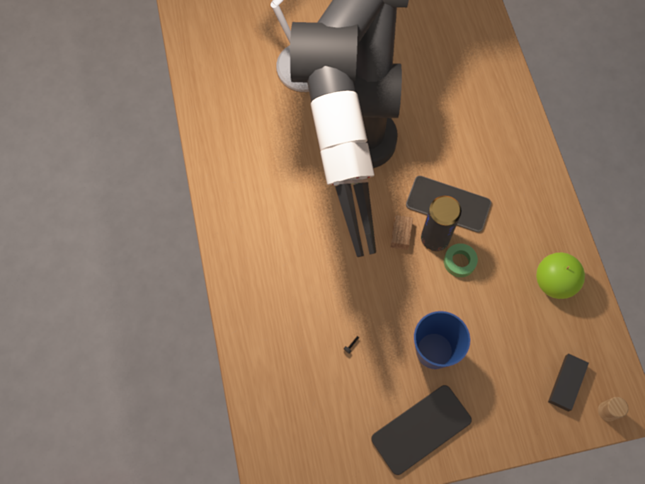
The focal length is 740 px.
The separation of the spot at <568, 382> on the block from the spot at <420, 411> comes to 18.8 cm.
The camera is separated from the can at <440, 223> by 90.5 cm.
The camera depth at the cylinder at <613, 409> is 88.3 cm.
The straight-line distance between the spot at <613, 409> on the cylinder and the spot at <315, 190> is 47.4 cm.
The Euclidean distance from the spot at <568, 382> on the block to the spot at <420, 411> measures 18.8 cm.
